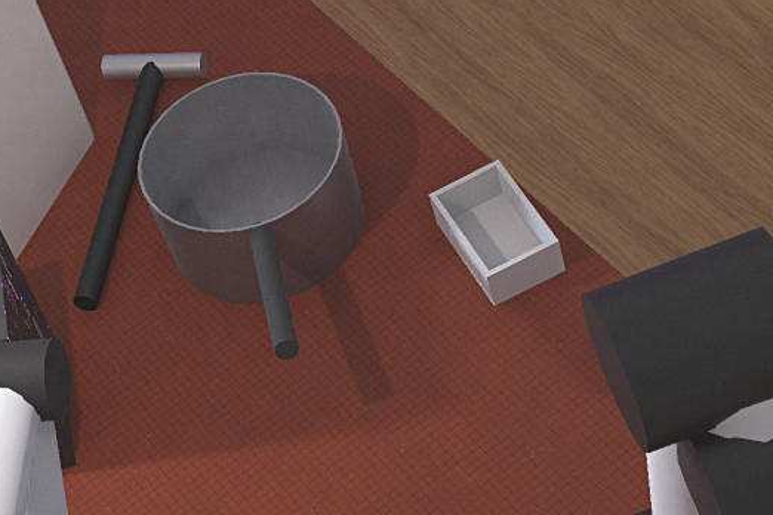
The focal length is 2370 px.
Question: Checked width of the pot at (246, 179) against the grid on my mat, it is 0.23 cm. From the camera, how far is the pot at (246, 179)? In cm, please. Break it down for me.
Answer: 0.23 cm can't be right, so I'll go by the picture.
Physical size ≈ 22.8 cm
Edges: (166, 111), (342, 261)
Apparent size = √((342 - 166)² + (261 - 111)²) = 231 px
Depth = focal length · physical size / apparent size = 2370 · 22.8 / 231 = 233.9 cm
